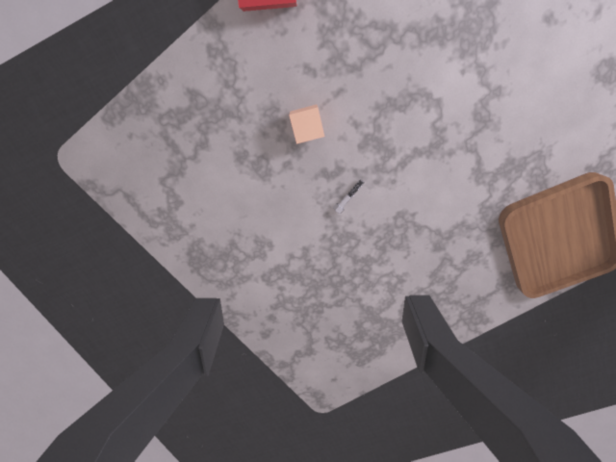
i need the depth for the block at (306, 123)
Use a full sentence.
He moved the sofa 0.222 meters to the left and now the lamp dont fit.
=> The distance between the lens and the block at (306, 123) is 0.297 meters.
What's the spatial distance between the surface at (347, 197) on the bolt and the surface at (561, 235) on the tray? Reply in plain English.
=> Straight-line distance, the surface at (347, 197) on the bolt to the surface at (561, 235) on the tray: 0.222 meters.
